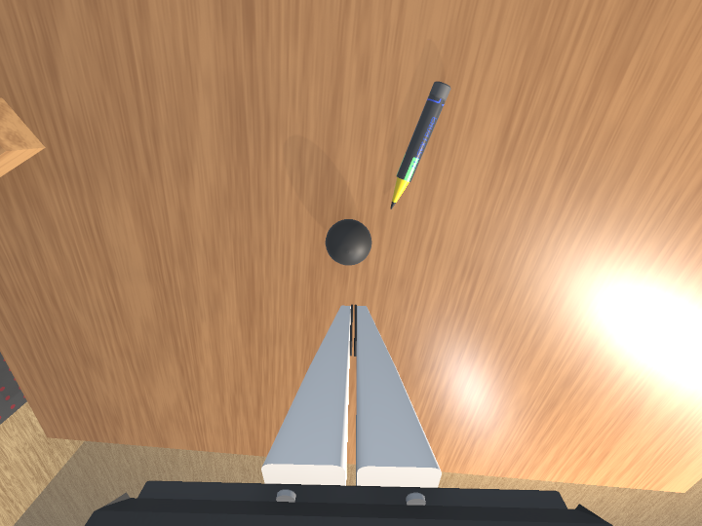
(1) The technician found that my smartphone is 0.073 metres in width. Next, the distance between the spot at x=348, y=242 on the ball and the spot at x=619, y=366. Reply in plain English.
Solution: A string stretched from the spot at x=348, y=242 on the ball to the spot at x=619, y=366 would measure 0.38 metres.
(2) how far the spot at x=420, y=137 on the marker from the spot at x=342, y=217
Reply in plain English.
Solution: The segment joining the spot at x=420, y=137 on the marker and the spot at x=342, y=217 has a length of 0.097 metres.
